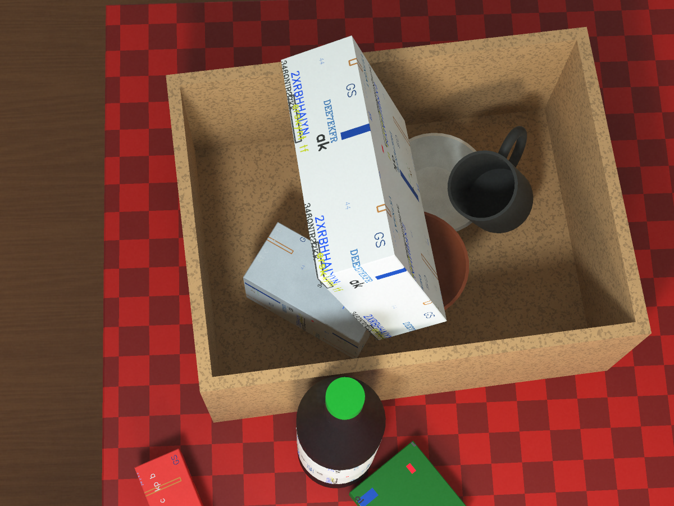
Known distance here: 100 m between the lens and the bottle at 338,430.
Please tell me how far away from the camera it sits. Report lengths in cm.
I think there's been a mix-up: it looks like 101.3 centimetres, not 100 m.

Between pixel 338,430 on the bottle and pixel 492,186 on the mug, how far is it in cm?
About 36.6 centimetres apart.

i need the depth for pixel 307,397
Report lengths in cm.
It's 105.9 centimetres away.

